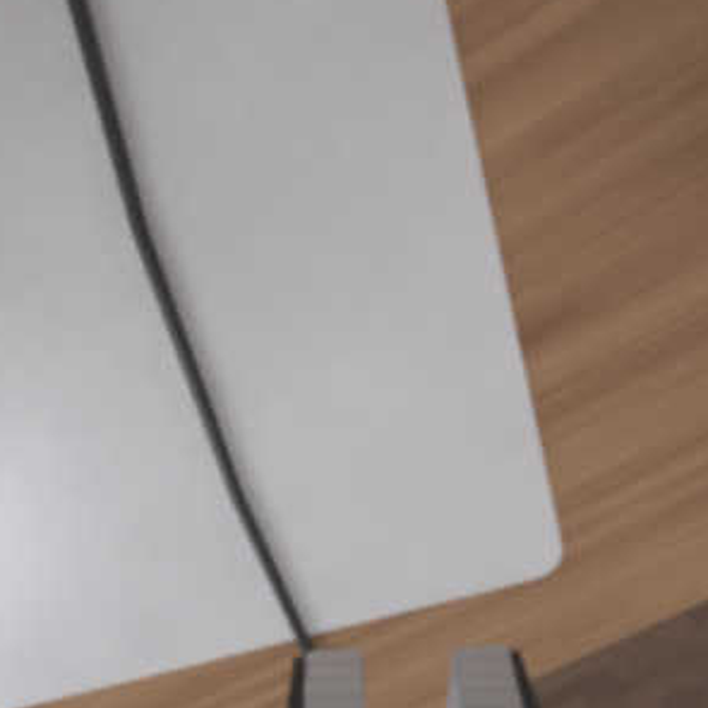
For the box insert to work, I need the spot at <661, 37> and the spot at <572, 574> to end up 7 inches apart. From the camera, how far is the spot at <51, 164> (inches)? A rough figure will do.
6
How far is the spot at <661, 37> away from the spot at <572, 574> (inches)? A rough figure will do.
5
